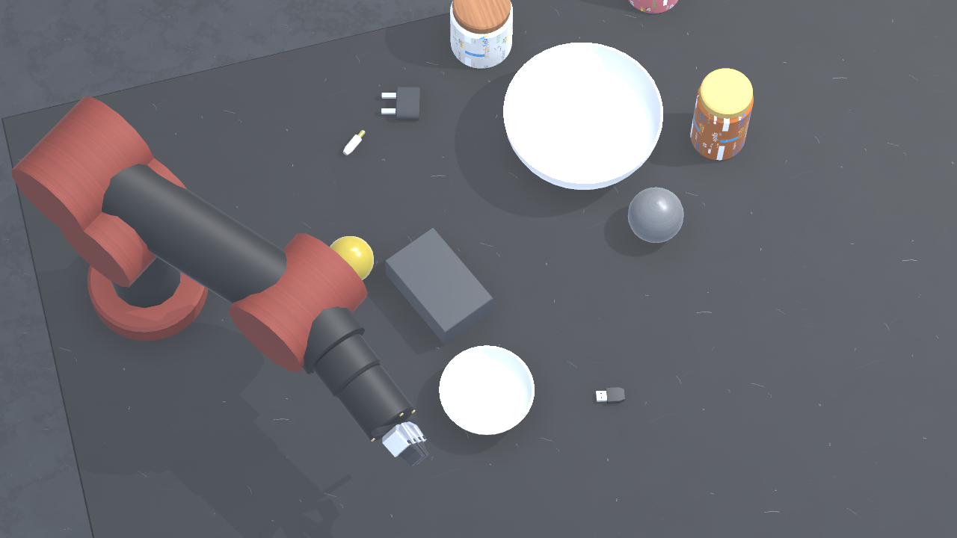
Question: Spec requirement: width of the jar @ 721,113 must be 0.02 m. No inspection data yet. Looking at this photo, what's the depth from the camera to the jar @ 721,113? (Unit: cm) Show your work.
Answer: Physical span: about 6.5 cm
Edge pixels: (695, 108), (749, 119)
Span in the image = sqrt((749 - 695)^2 + (119 - 108)^2) = 55 px
Focal length: about 2430 px
Distance = focal length * physical span / span in the image = 2430 * 6.5 / 55 = 287.2 cm
